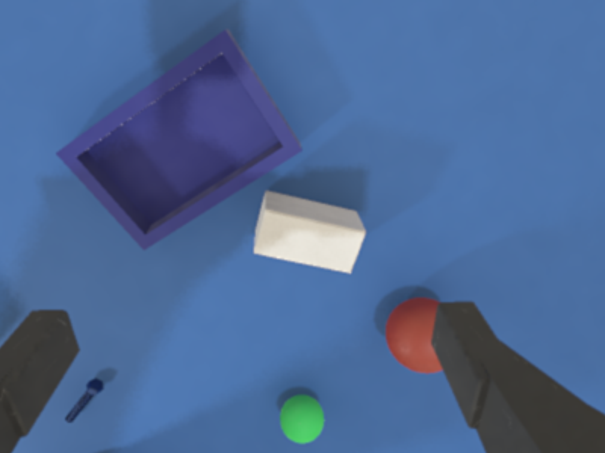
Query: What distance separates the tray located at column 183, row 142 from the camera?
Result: 20.6 centimetres
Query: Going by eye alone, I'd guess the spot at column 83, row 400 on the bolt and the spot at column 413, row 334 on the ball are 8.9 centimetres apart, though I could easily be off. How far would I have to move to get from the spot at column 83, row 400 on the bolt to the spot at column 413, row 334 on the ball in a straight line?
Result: 21.6 centimetres
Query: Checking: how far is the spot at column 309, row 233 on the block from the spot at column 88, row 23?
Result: 13.9 centimetres
